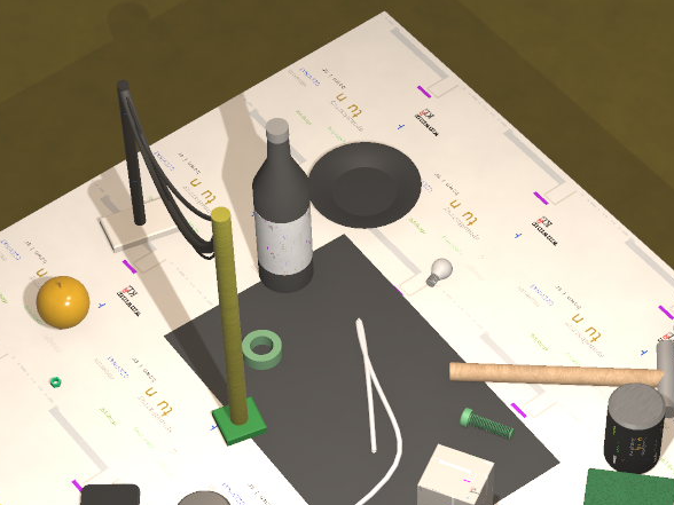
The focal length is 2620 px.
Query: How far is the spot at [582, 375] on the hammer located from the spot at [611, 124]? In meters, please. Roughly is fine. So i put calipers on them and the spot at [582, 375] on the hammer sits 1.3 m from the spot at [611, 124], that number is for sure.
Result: 1.3 m
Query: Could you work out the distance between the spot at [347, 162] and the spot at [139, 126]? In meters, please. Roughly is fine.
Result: 0.3 m
